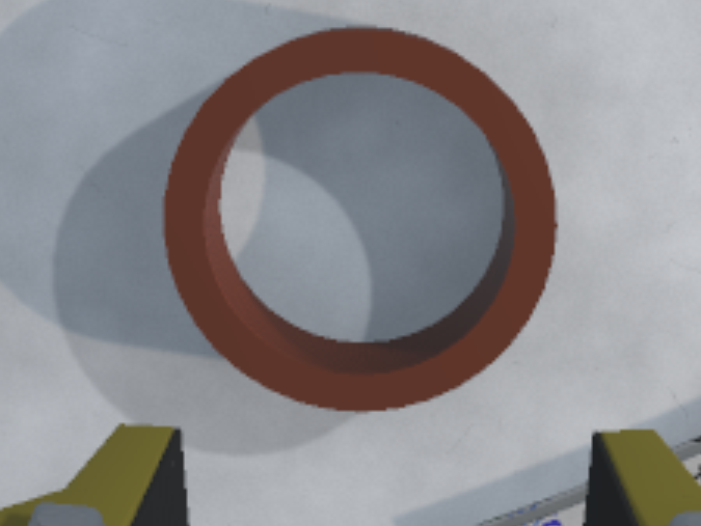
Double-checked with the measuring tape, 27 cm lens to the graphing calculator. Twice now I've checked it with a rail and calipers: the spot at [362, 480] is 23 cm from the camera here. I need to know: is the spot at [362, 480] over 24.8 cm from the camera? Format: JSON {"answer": false}
